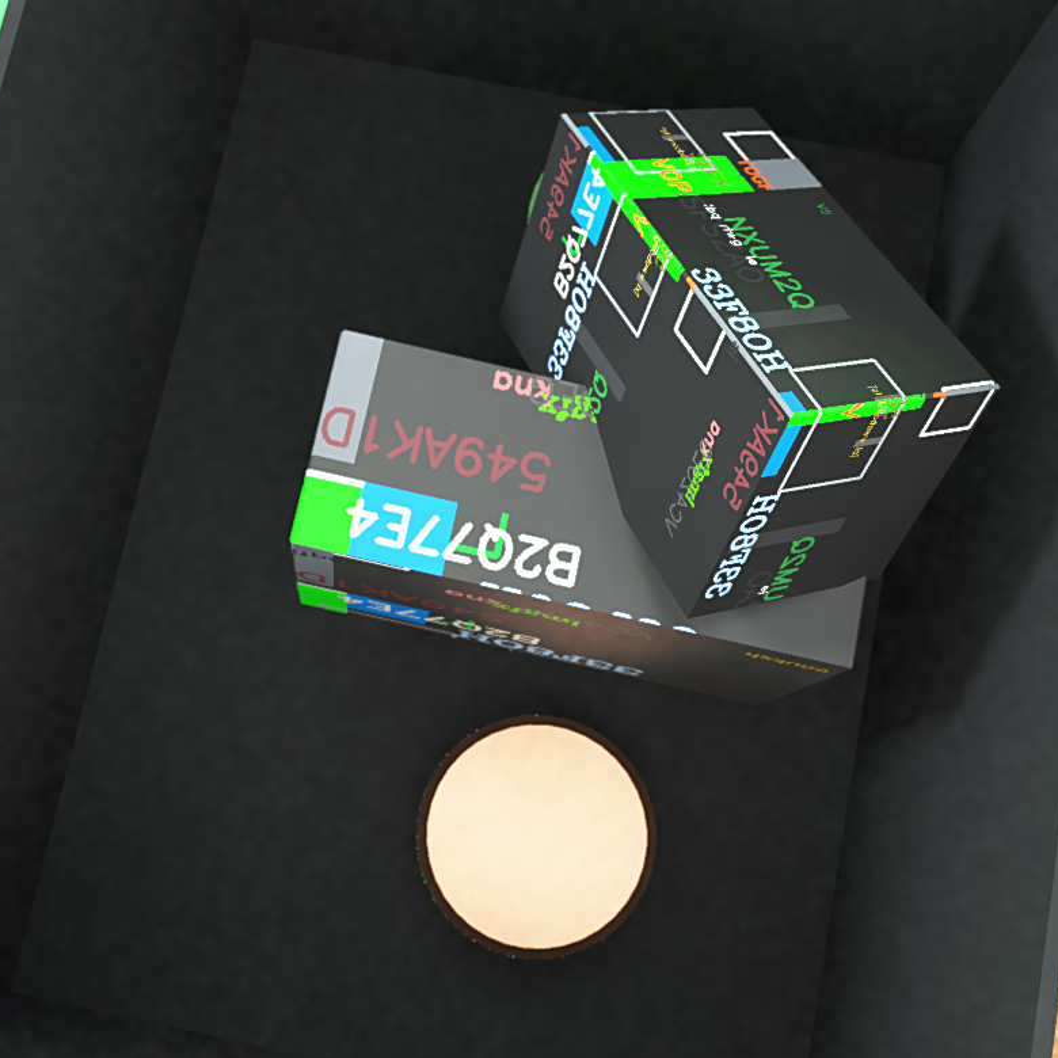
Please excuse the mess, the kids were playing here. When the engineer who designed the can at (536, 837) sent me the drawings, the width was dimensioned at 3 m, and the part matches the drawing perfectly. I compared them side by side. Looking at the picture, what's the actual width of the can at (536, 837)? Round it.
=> I think there's been a mix-up: it looks like 3 inches, not 3 m.
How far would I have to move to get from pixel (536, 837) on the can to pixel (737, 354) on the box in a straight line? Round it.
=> 9 inches.
